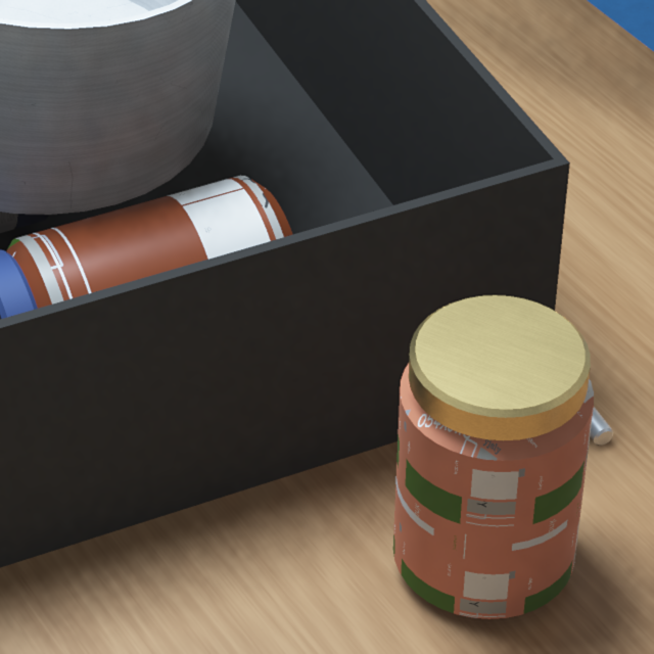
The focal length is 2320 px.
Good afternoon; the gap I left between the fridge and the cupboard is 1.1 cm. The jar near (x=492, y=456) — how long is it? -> ~12 cm
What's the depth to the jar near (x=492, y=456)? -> ~80.2 cm
